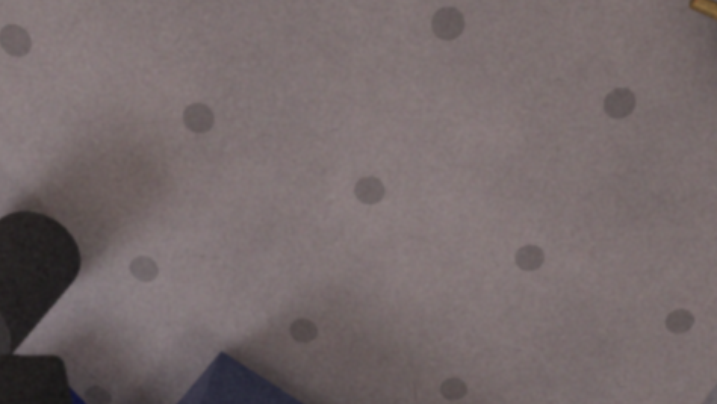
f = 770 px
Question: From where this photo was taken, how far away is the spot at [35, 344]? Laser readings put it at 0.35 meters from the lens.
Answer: 0.35 meters

